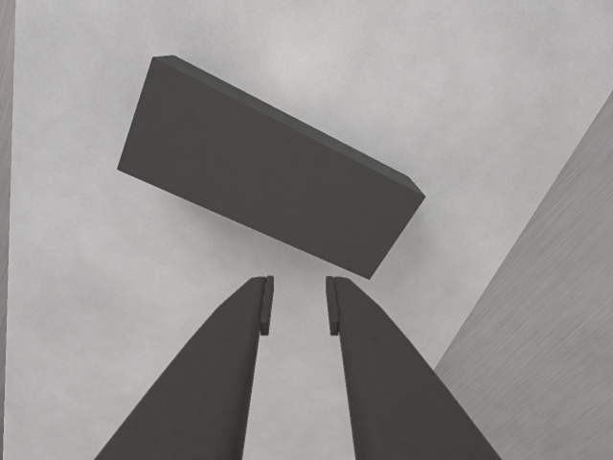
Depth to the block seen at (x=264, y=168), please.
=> 15.8 cm.
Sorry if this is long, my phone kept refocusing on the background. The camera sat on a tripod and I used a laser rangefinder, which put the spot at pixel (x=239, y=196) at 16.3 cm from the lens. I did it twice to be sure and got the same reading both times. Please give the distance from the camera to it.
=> 16.3 cm.
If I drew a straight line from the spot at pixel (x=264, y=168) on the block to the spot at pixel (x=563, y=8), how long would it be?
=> 14 cm.
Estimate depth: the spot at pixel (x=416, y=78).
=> 17.1 cm.
